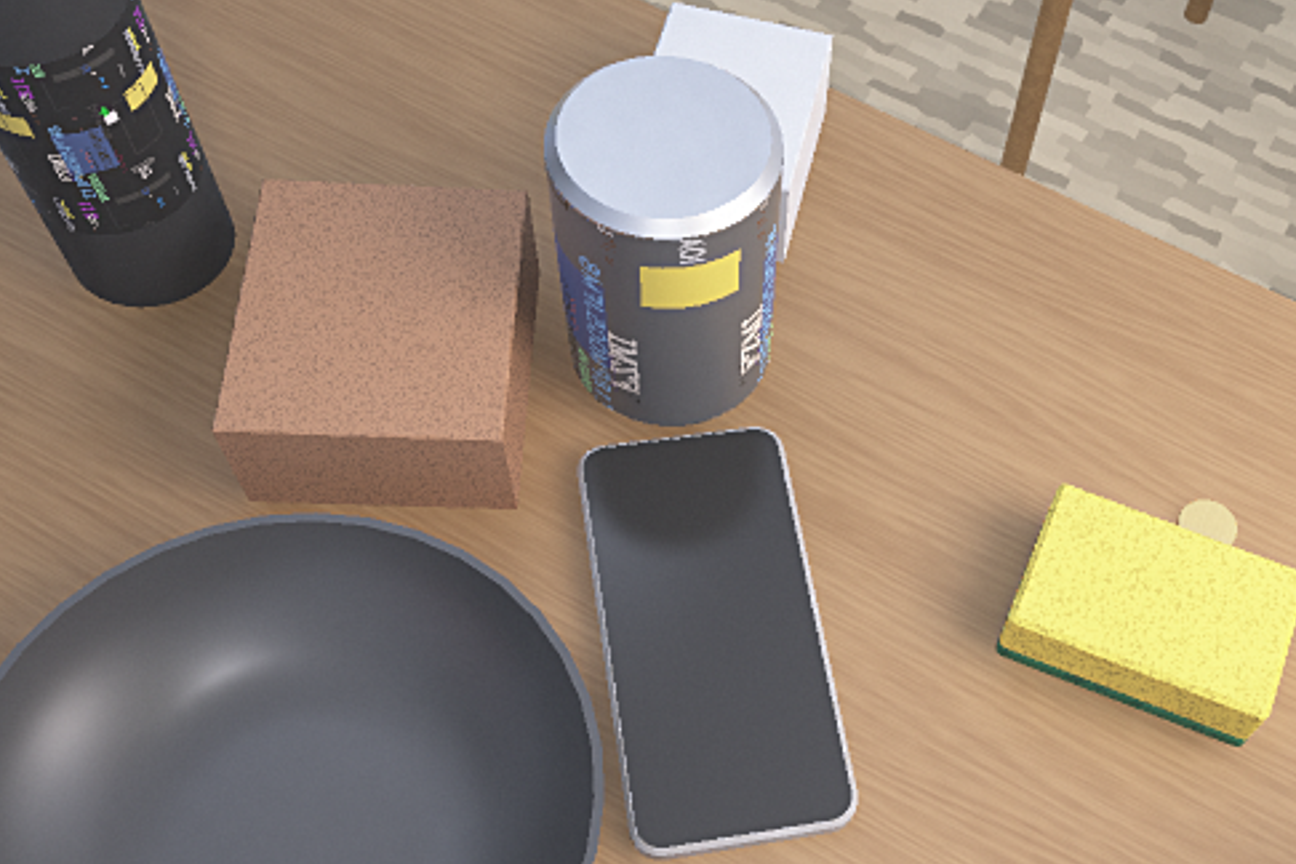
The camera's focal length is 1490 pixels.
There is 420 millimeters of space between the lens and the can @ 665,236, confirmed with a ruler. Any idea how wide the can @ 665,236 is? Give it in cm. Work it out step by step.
Distance from the camera ≈ 42.0 cm, as given
Endpoints: (556, 241), (777, 241)
Size in the image = 777 - 556 = 221 px
True size = distance from the camera · size in the image / focal length = 42.0 · 221 / 1490 = 6.2 cm
